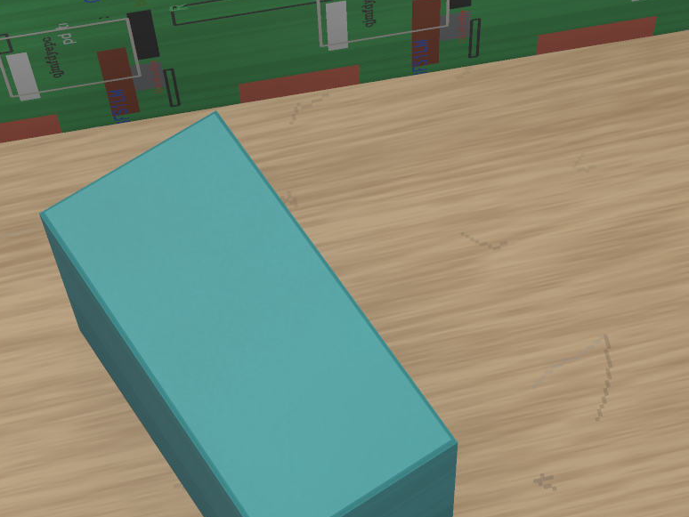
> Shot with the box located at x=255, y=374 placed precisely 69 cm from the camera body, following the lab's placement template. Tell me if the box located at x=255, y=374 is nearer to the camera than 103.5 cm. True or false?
true
